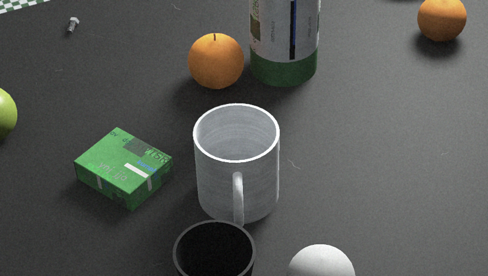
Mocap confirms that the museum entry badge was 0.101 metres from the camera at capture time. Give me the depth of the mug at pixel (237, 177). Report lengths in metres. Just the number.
0.826
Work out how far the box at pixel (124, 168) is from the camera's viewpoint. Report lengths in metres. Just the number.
0.915
